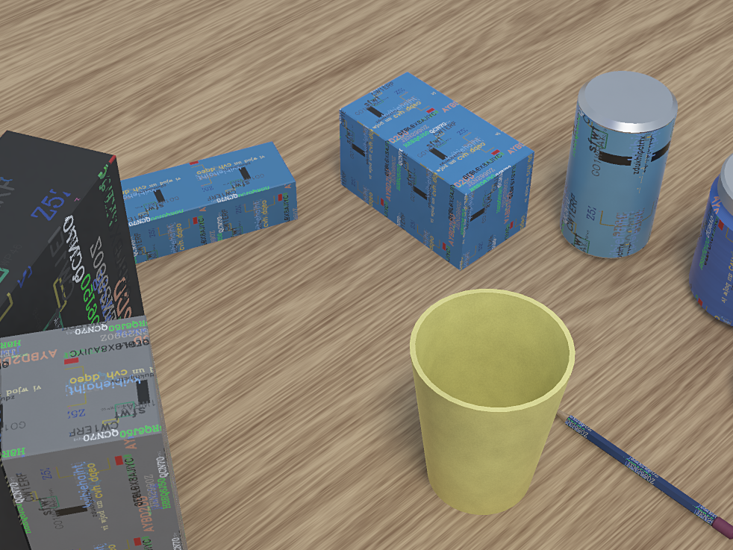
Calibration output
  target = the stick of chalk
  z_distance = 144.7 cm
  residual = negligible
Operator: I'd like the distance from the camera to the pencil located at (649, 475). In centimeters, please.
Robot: 76.2 cm
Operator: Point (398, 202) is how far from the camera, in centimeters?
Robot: 91.3 cm
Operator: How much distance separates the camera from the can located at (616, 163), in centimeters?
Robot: 83.9 cm
